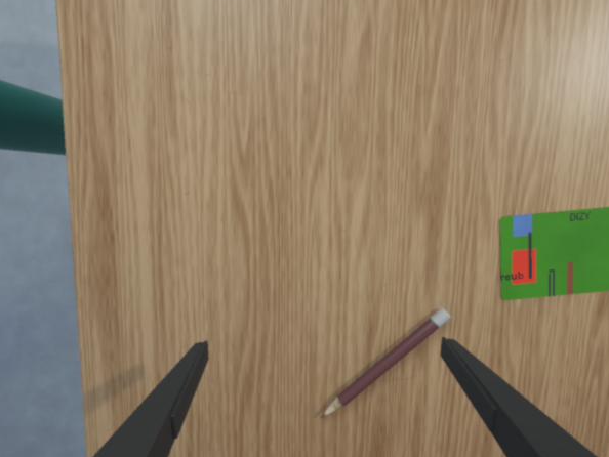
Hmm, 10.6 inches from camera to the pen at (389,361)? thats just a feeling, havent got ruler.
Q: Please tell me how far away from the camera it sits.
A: Around 9 inches.
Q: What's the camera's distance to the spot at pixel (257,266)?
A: Around 9 inches.
